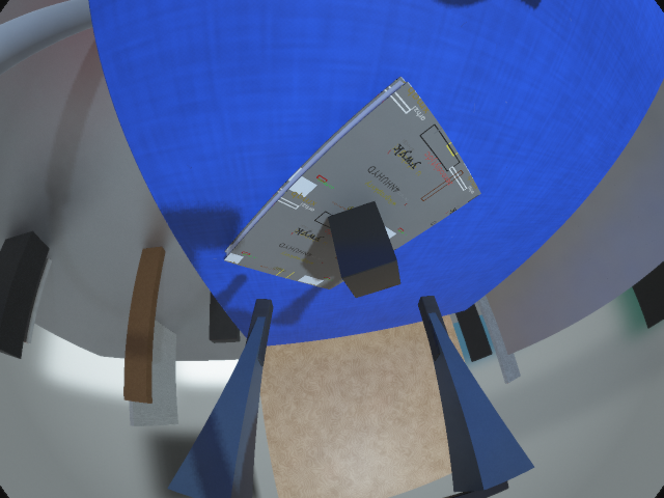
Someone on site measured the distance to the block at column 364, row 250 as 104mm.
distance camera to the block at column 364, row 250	104mm.
